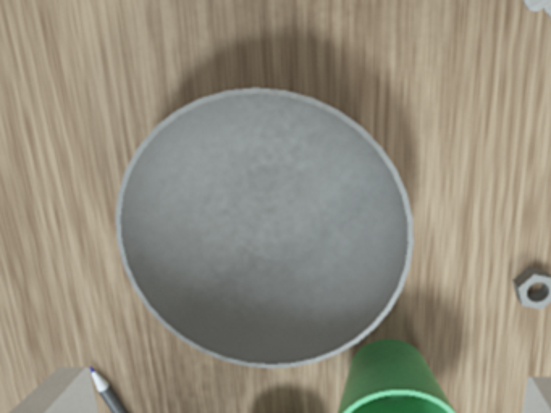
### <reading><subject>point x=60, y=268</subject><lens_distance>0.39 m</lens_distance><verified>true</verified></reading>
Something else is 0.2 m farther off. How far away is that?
0.59 m

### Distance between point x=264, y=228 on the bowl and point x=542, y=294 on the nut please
0.213 m

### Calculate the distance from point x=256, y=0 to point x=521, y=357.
0.329 m

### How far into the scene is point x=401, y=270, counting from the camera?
0.29 m

